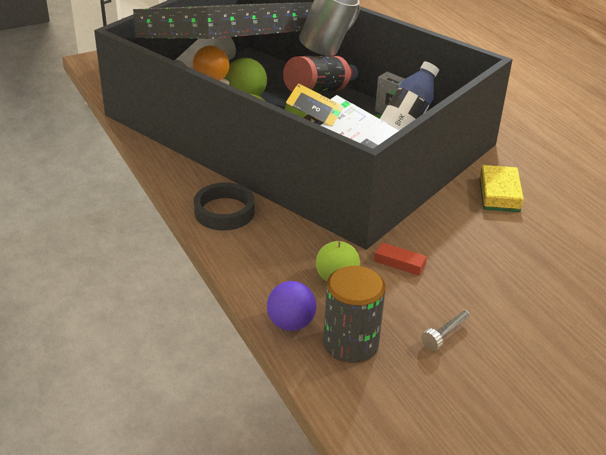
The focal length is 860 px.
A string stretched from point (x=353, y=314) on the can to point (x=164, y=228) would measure 152.6 centimetres.
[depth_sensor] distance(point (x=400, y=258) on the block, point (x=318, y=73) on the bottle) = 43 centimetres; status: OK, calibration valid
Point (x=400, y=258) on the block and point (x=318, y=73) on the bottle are 43 centimetres apart.
